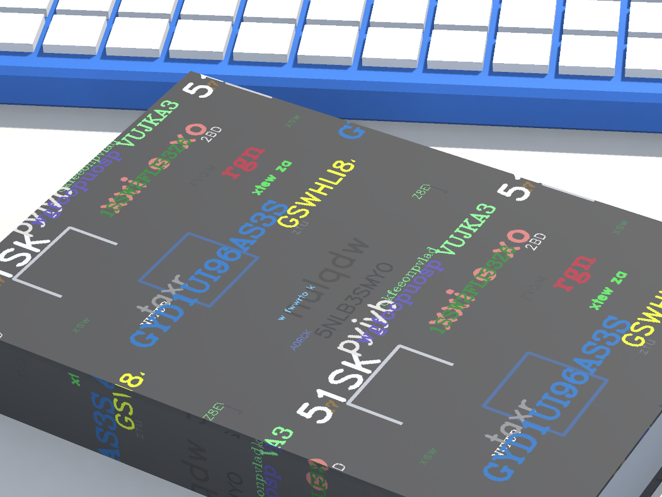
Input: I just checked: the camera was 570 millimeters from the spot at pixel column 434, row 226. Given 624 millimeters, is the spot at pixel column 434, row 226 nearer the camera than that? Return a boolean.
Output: True
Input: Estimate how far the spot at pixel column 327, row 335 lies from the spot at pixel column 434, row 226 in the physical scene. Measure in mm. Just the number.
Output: 41
